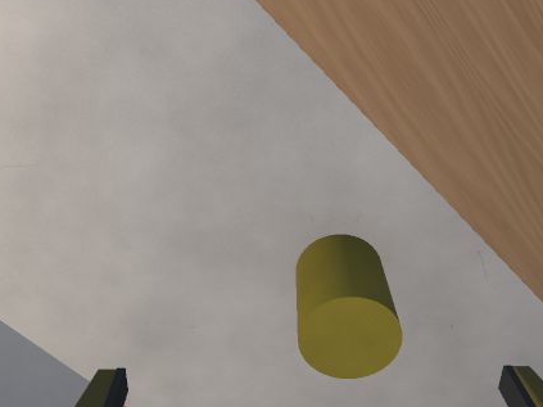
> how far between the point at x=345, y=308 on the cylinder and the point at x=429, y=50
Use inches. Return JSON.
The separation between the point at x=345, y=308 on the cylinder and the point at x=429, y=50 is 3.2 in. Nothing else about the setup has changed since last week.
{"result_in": 3.2}
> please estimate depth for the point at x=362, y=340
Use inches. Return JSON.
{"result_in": 6.2}
